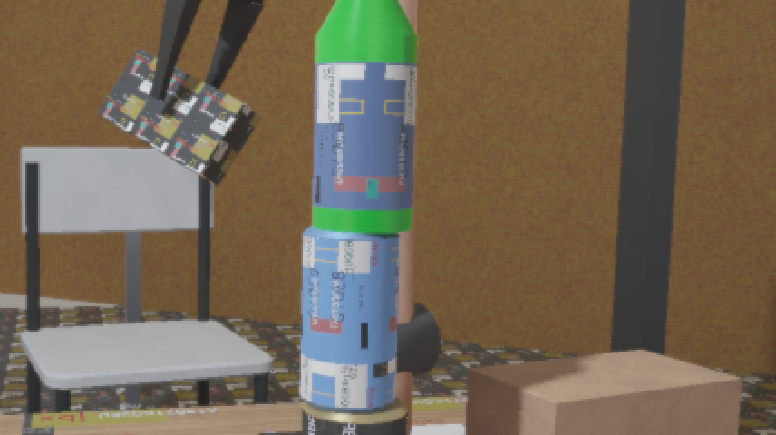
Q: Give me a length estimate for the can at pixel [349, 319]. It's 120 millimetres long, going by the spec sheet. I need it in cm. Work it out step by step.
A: True span ~ 12.0 cm (given)
So the length is 12.0 cm.
